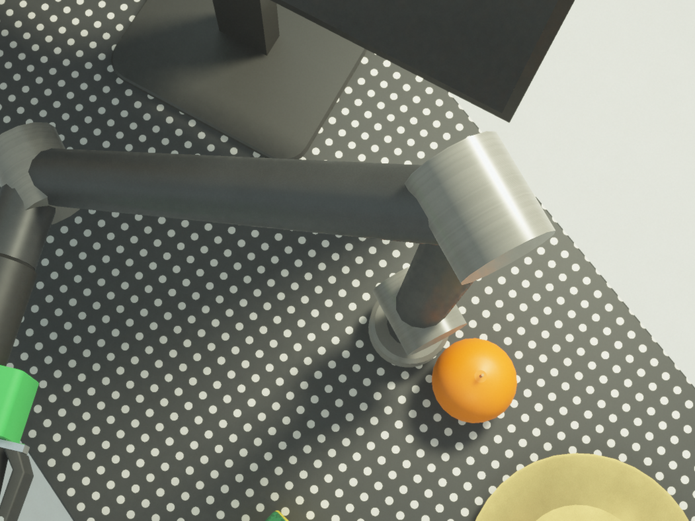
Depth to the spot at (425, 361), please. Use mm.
The z-distance from the camera to the spot at (425, 361) is 840 millimetres.
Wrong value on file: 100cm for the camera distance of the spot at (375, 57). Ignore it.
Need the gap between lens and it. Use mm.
Along the camera's viewing axis, the spot at (375, 57) is 930 millimetres out.
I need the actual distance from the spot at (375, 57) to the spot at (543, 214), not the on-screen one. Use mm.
The 3D distance between the spot at (375, 57) and the spot at (543, 214) comes to 499 millimetres.
